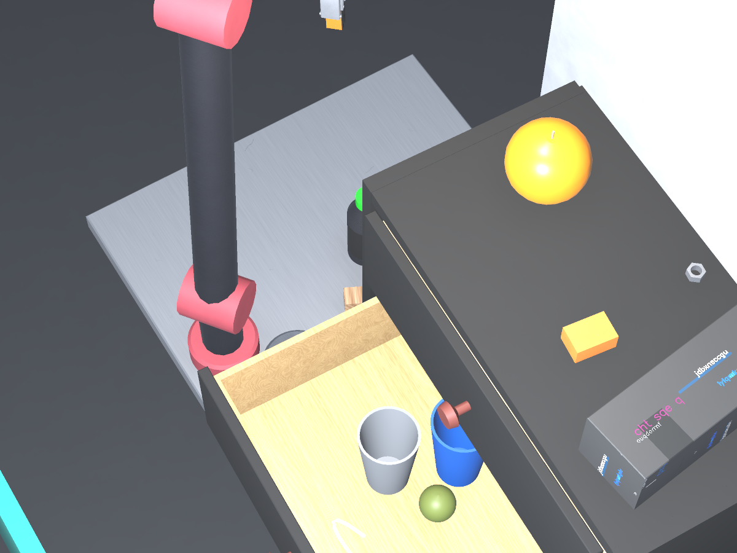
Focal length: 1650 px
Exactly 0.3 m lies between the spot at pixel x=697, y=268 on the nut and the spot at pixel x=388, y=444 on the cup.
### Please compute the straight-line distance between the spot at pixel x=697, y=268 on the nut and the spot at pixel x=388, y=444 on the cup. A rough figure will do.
0.3 m

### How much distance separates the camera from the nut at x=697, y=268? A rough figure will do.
1.2 m

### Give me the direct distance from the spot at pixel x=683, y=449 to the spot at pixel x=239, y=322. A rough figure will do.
0.5 m

